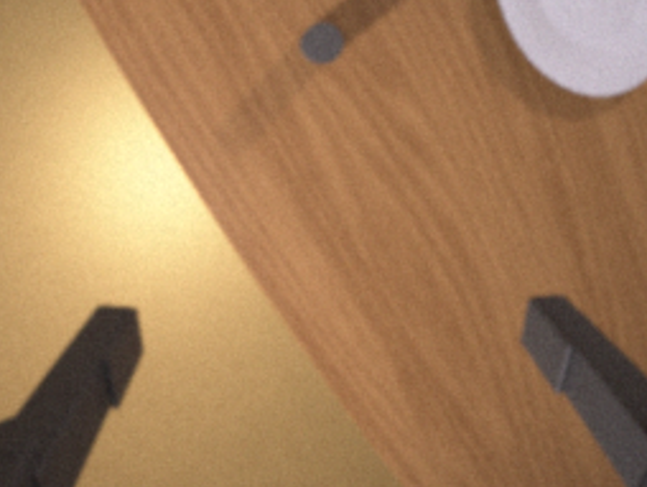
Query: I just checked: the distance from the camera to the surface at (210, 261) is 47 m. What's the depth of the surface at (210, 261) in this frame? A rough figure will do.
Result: That 47 m doesn't fit this picture. I'd estimate 47 inches.
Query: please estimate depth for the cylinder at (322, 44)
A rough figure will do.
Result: 13 inches from the camera.
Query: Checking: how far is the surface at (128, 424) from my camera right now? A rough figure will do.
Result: Around 53 inches.
